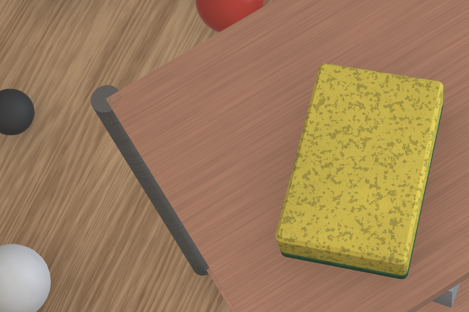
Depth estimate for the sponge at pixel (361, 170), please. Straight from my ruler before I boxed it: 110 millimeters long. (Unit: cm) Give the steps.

Real size ≈ 11.0 cm (from the question)
Edge pixels: (339, 266), (379, 72)
Size in pixels = √((379 − 339)² + (266 − 72)²) = 198 px
Focal length ≈ 1100 px
Depth = focal length × real size ÷ size in pixels = 1100 × 11.0 ÷ 198 = 61.1 cm
